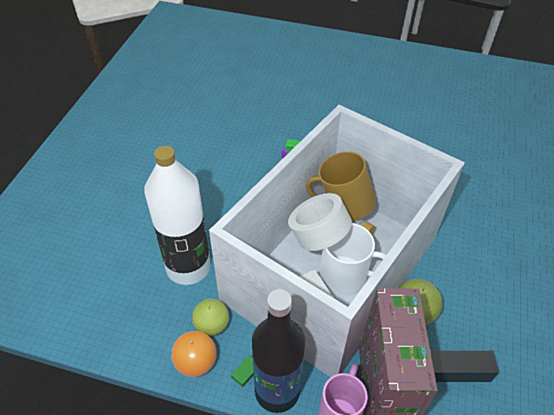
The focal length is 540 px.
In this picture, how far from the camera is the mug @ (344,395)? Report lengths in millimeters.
878

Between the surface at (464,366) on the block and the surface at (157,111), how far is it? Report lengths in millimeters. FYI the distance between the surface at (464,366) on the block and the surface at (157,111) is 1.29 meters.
1290

